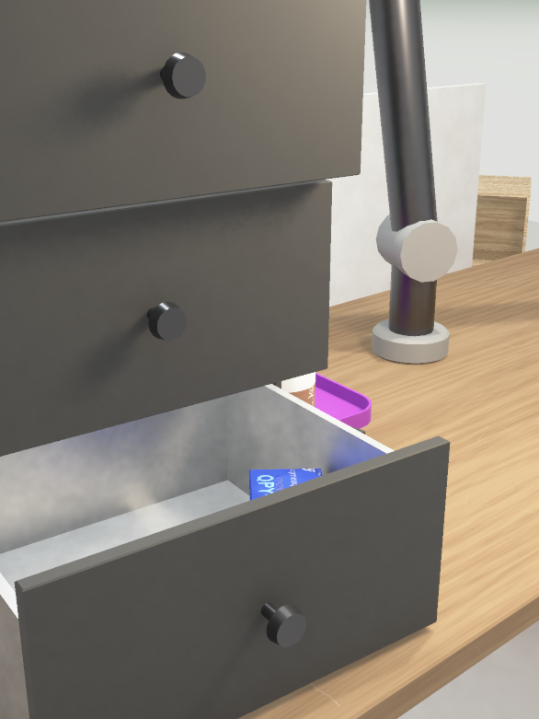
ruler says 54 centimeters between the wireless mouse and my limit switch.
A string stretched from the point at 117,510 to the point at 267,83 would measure 44 centimeters.
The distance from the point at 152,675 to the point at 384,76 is 83 centimeters.
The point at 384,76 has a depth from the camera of 117 centimeters.
